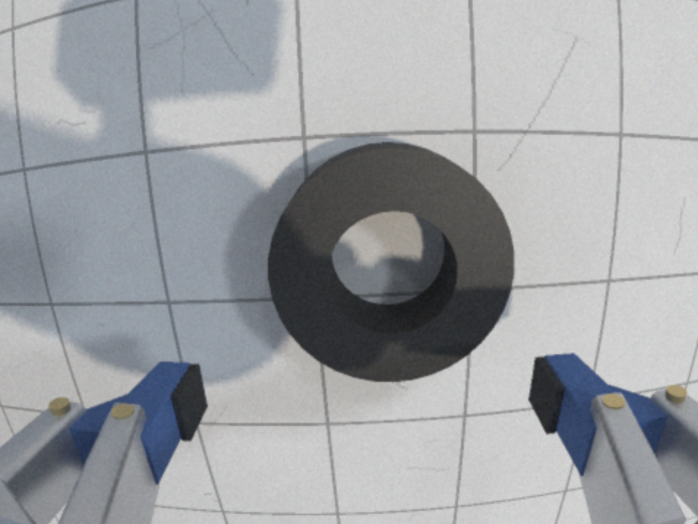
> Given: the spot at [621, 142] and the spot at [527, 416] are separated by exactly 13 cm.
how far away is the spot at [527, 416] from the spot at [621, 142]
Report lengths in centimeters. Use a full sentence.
A straight line from the spot at [621, 142] to the spot at [527, 416] would be 13 cm long.
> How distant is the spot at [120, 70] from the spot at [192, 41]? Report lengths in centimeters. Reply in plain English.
Straight-line distance, the spot at [192, 41] to the spot at [120, 70]: 3 cm.
